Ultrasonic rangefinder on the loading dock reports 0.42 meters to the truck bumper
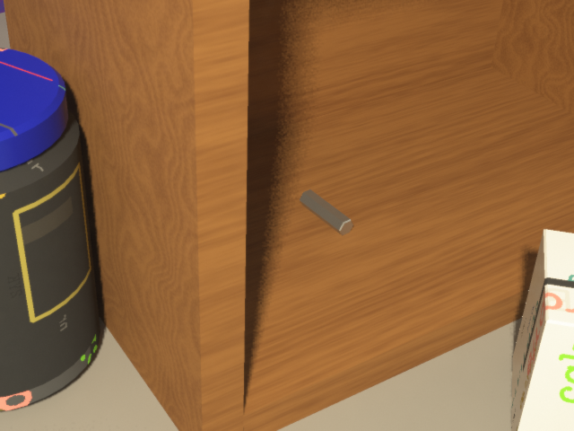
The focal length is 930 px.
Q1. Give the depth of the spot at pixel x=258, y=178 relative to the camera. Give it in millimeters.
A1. 491 mm

